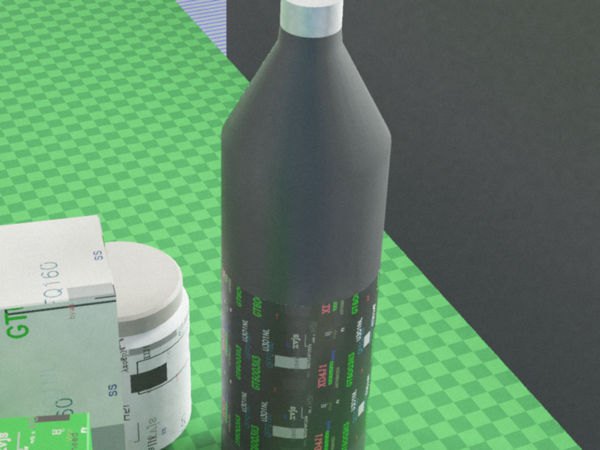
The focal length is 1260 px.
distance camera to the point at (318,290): 652 mm
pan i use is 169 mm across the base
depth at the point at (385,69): 1290 mm
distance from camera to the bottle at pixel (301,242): 634 mm
